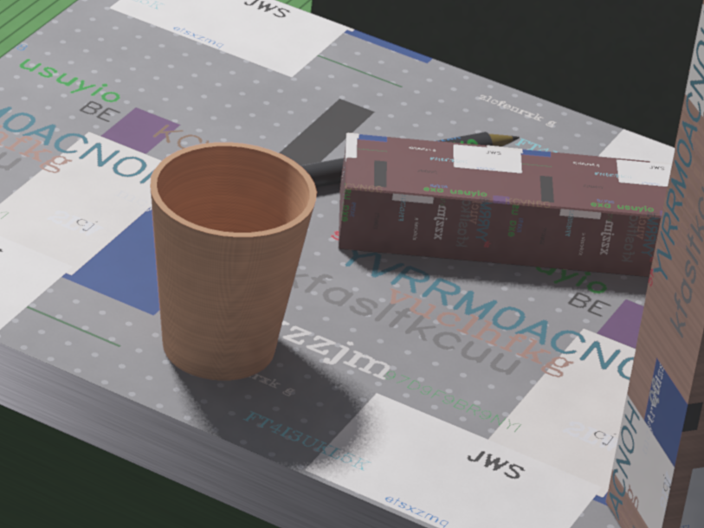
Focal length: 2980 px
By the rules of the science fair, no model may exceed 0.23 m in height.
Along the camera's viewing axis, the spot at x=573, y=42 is 1.87 m out.
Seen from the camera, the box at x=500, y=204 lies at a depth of 1.45 m.
